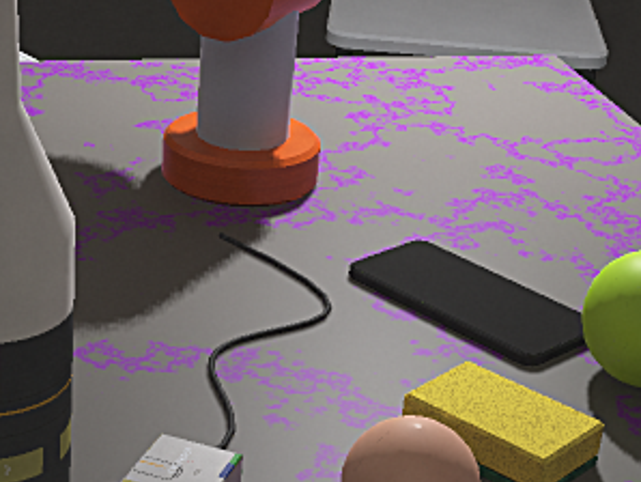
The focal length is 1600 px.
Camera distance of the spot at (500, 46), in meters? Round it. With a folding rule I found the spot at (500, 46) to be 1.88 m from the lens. 1.88
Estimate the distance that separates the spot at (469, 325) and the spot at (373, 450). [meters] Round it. 0.19
